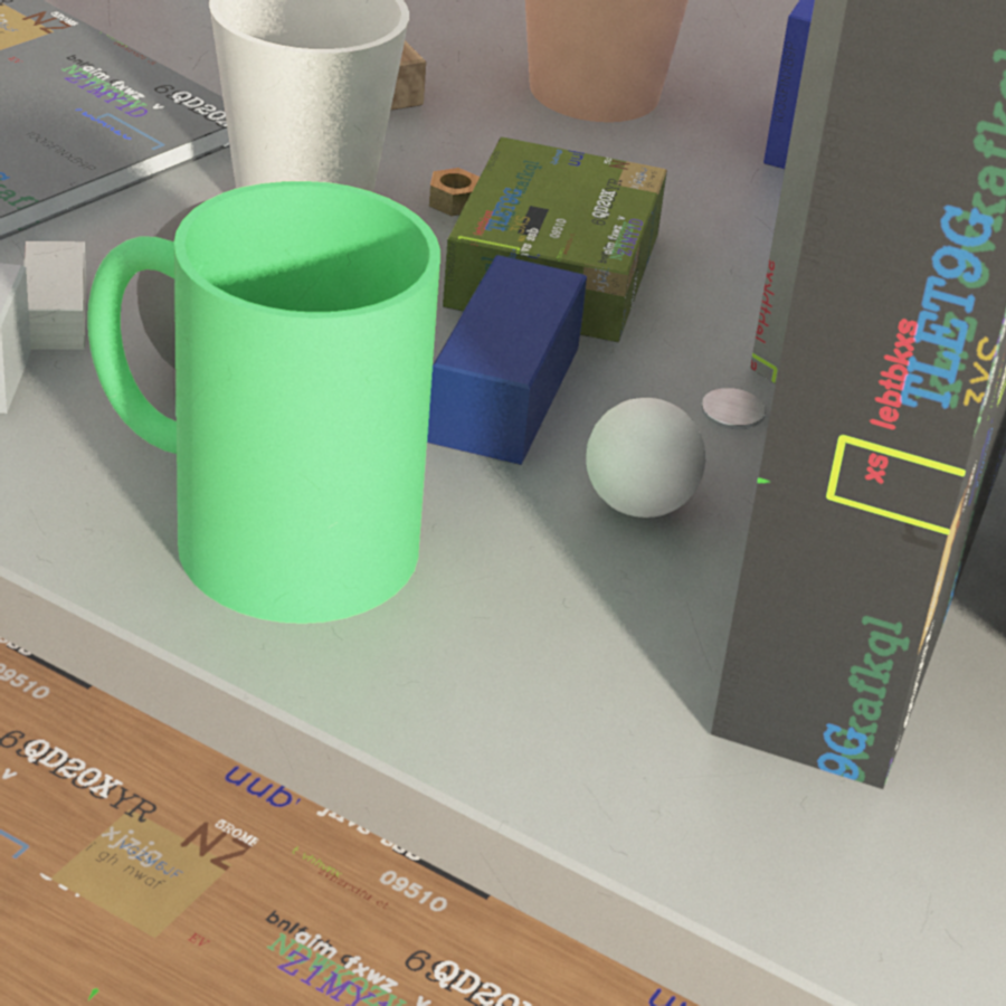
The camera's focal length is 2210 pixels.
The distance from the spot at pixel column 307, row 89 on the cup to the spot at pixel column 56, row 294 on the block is 11.9 centimeters.
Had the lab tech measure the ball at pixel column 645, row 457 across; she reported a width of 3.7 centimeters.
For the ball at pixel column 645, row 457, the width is 3.7 centimeters.
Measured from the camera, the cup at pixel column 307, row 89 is 77.1 centimeters away.
